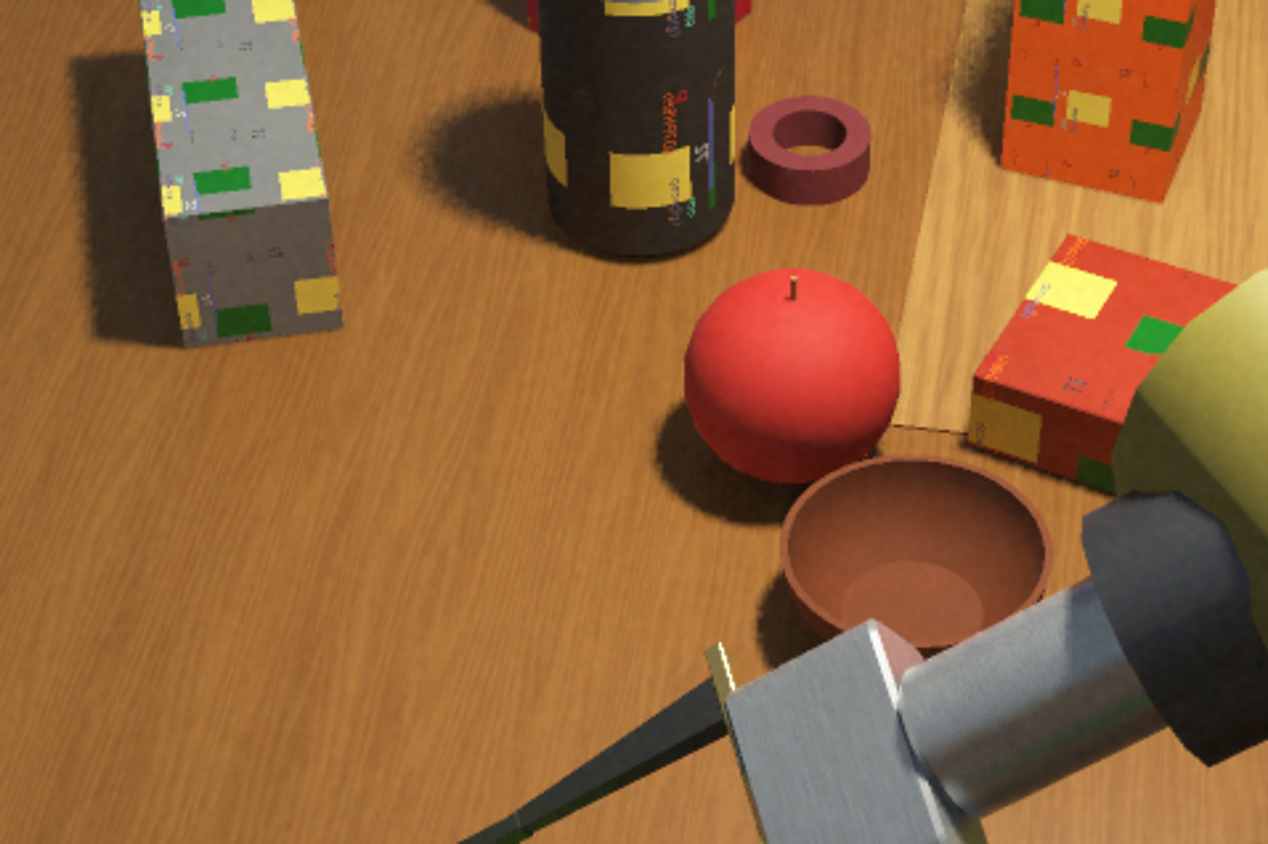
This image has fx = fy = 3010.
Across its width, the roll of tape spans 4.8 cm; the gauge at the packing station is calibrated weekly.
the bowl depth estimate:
107.2 cm
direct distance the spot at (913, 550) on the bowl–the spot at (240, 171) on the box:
29.3 cm
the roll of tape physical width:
4.8 cm
